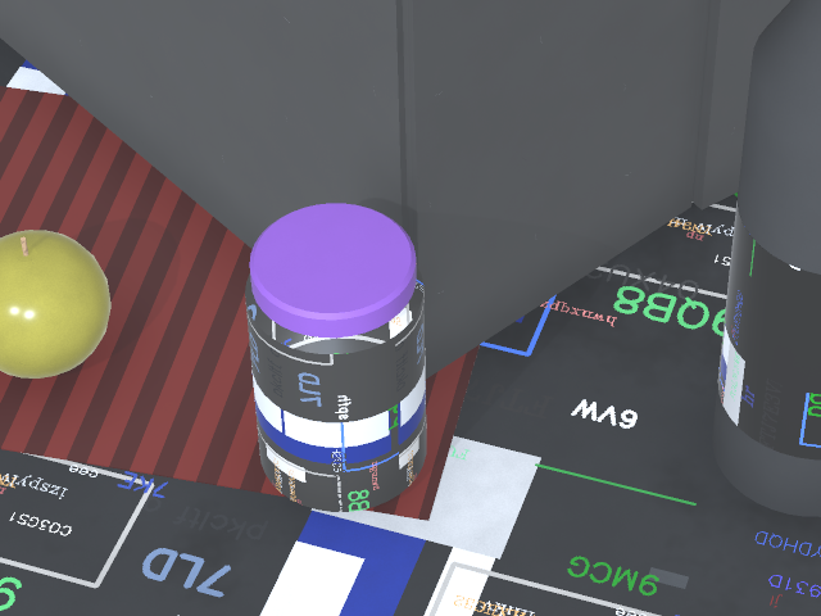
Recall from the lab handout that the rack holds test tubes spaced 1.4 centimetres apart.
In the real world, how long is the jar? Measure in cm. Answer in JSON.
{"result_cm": 14.4}
